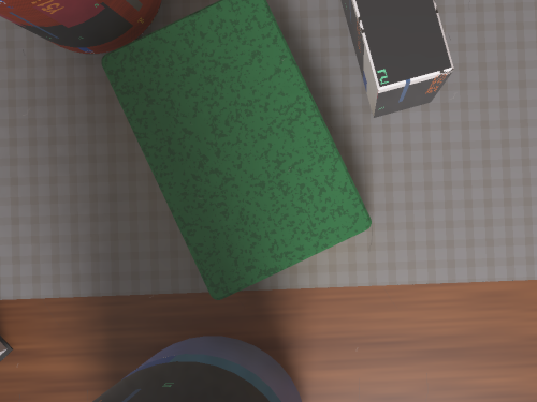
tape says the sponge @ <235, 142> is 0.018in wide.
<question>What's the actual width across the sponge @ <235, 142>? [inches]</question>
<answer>0.018in can't be right. It looks like about 2.8in.</answer>
